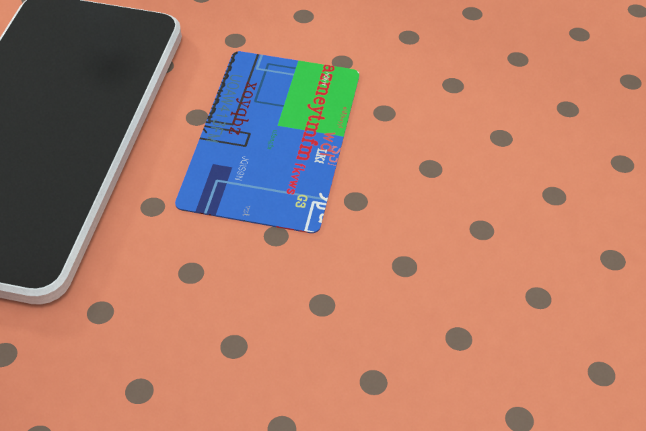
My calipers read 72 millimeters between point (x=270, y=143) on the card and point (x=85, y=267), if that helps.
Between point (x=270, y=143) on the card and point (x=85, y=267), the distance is 72 millimeters.
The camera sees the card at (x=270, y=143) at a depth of 304 millimeters.
